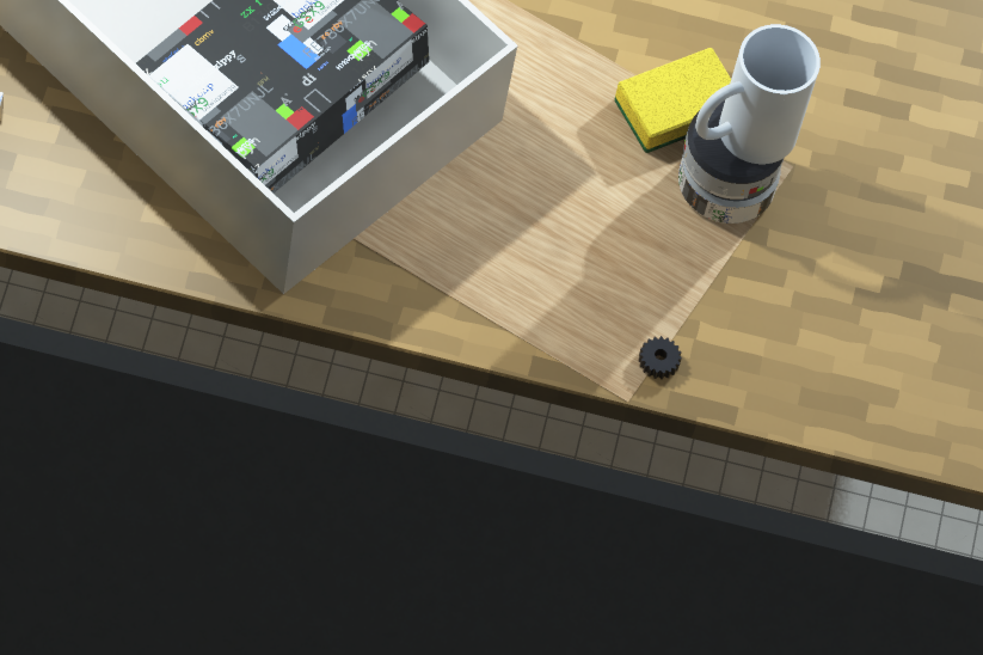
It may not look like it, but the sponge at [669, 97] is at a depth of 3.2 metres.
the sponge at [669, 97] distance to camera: 3.2 metres.
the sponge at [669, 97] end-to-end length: 0.08 metres.
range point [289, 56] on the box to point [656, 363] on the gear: 0.32 metres.
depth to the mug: 3.07 metres.
